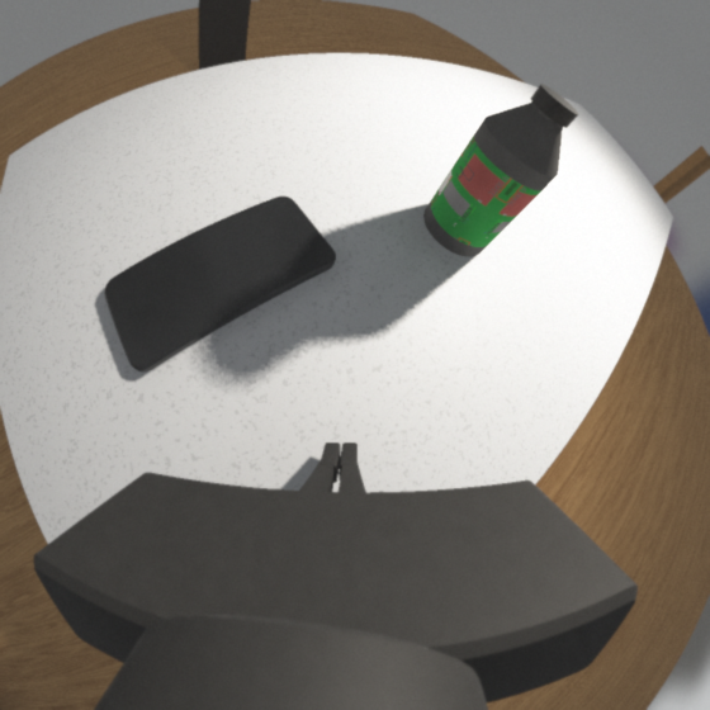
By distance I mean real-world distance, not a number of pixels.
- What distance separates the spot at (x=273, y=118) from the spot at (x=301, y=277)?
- That's roughly 20cm.
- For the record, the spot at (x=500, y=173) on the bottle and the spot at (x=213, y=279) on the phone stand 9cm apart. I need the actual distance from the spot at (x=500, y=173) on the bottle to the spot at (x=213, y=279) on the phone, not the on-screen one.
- 9cm
